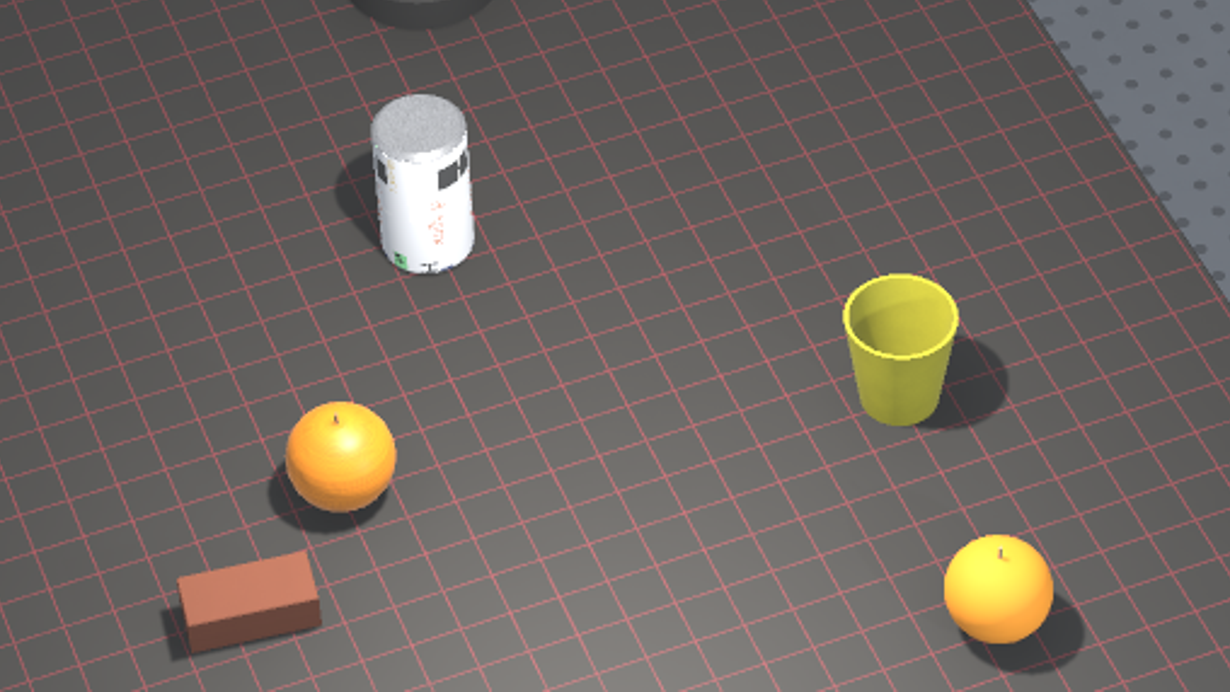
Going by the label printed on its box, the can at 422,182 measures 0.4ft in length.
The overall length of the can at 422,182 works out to 0.4ft.
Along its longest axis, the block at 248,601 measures 0.3ft.
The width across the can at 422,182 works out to 0.2ft.
